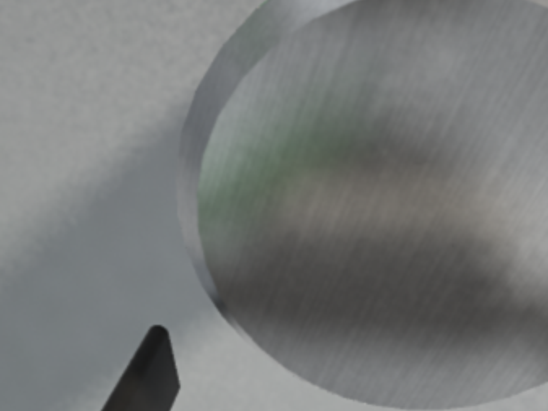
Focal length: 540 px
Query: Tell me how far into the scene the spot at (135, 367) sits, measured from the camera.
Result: ~0.102 metres
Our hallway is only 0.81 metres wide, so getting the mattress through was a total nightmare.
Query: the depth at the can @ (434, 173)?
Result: ~0.061 metres
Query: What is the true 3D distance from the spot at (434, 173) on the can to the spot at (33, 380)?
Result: ~0.26 metres
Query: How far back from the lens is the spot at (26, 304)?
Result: ~0.248 metres
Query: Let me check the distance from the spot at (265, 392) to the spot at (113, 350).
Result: ~0.071 metres
